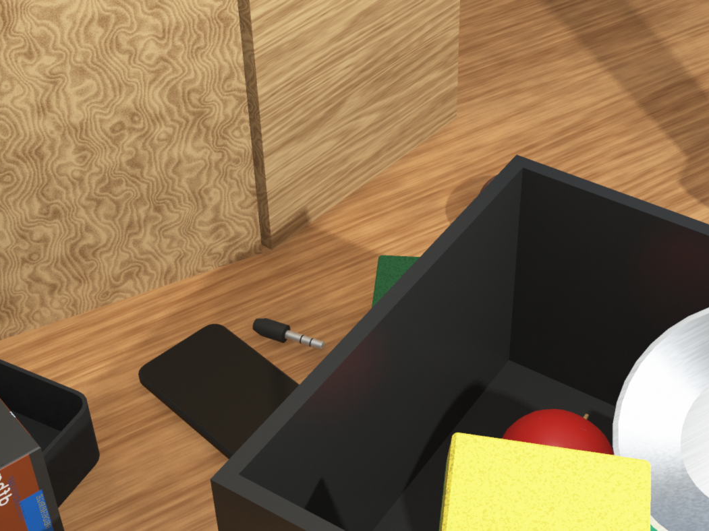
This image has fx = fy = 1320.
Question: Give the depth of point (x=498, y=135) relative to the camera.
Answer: It's 110.8 cm away.

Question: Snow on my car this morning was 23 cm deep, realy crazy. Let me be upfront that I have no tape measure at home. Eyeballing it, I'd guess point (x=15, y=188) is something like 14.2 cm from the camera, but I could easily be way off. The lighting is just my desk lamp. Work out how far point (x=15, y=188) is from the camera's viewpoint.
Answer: 87 cm or so.

